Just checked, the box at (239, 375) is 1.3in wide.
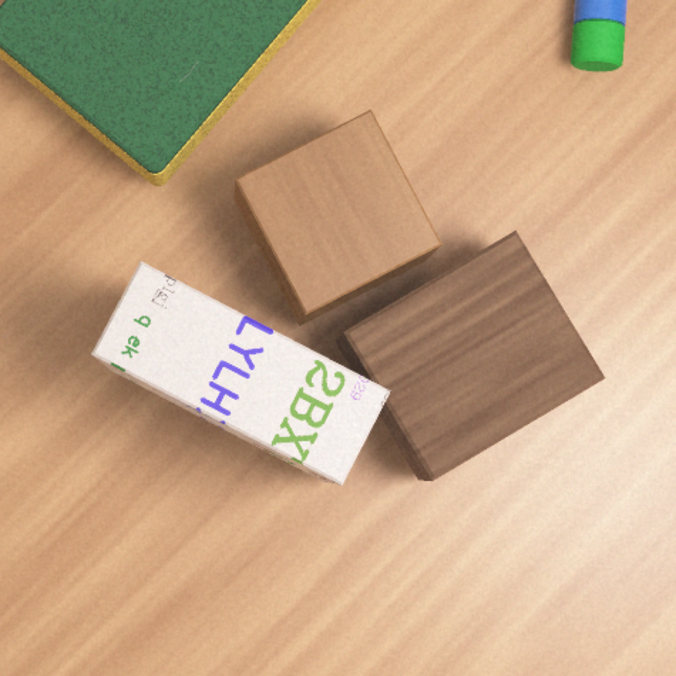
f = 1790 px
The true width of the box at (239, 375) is 1.3in.
